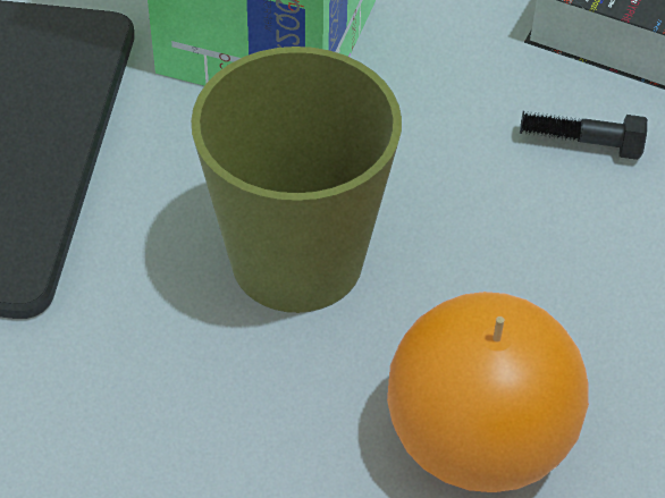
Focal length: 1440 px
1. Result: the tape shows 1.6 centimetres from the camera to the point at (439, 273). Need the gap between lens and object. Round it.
It looks closer to 54 centimetres, so I'd double-check that 1.6 centimetres.
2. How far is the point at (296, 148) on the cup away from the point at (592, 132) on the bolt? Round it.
12 centimetres.
